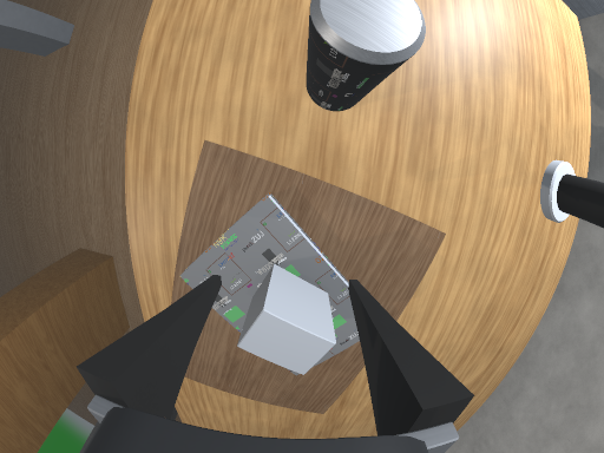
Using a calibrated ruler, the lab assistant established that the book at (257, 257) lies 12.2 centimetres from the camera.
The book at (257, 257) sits 12.2 centimetres from the camera.
